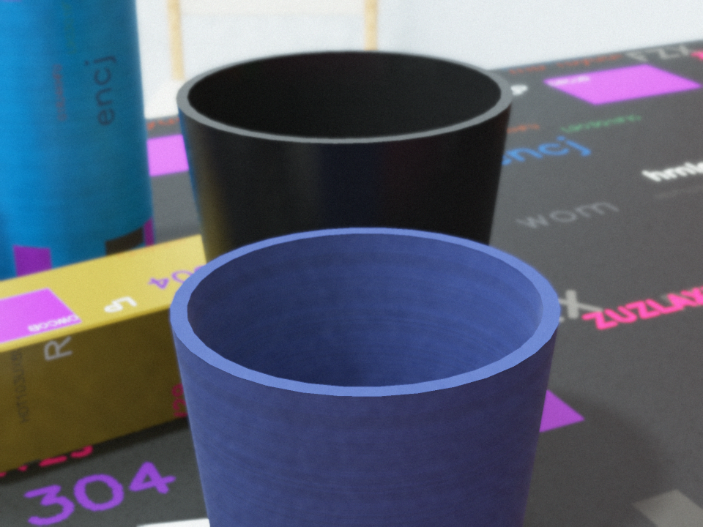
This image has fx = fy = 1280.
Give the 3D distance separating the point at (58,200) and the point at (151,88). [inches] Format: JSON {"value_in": 132.7}
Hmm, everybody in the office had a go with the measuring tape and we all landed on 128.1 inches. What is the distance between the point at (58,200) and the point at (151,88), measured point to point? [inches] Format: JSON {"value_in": 128.1}
